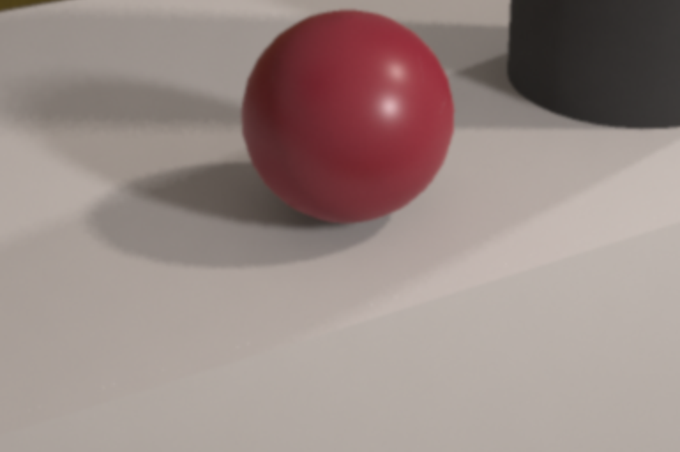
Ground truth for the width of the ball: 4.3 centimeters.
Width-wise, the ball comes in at 4.3 centimeters.
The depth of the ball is 28.4 centimeters.
